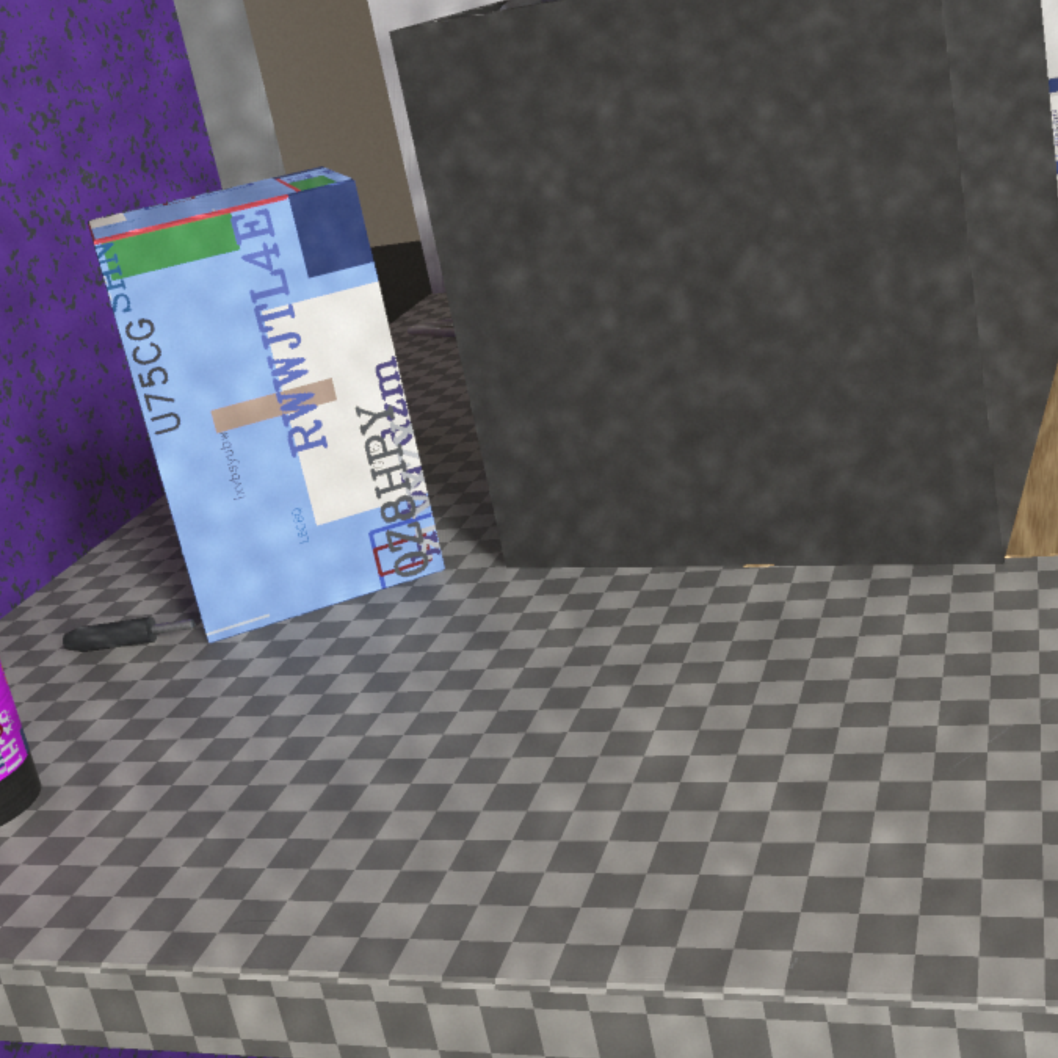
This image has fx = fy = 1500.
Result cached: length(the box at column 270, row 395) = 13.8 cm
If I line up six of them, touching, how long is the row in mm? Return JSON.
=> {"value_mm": 828}
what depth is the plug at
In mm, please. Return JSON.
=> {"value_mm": 488}
